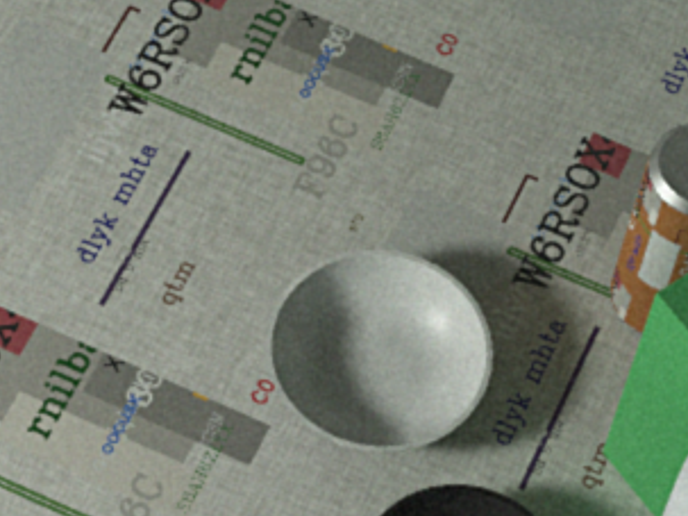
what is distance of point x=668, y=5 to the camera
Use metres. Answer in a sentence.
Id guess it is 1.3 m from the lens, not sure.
Its depth is about 1.58 m.

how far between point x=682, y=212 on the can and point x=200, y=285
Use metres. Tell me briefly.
Around 0.26 m, point to point.

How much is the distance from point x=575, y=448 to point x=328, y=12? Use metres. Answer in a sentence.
That's roughly 0.29 m.

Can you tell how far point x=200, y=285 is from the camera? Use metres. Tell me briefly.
Looks like 1.47 m.

